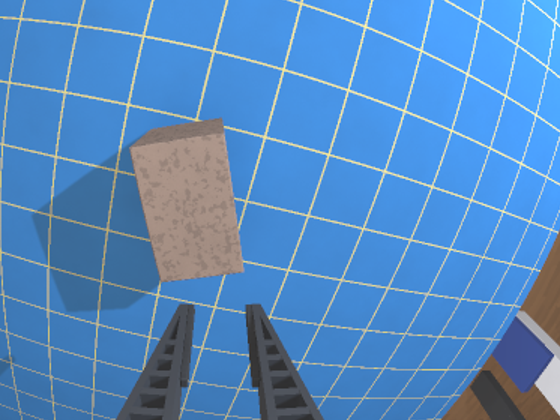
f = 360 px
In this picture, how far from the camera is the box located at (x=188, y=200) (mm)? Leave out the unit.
197
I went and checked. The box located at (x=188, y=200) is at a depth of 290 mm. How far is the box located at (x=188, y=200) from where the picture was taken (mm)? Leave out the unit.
290
